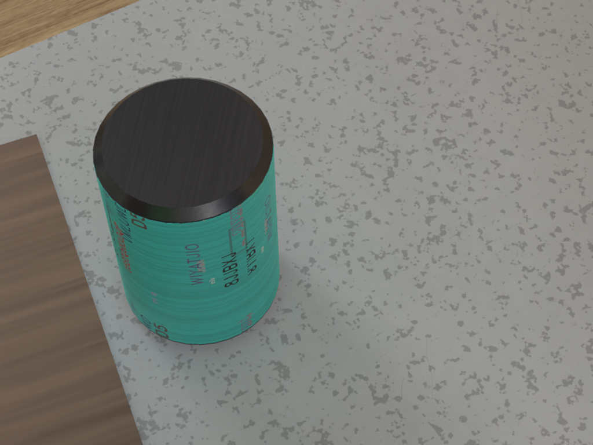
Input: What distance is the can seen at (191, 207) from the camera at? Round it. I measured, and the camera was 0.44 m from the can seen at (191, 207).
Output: 0.44 m.
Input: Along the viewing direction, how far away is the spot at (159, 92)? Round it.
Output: 0.47 m.
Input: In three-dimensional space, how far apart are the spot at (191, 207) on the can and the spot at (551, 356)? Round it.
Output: 0.17 m.
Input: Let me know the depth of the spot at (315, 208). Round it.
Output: 0.55 m.
